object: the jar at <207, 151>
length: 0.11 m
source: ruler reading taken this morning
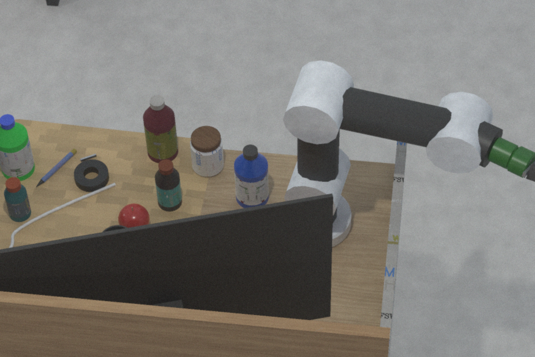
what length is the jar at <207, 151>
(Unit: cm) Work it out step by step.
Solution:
Actual size ≈ 11.0 cm, as given
No estimate is needed, so the answer is 11.0 cm.
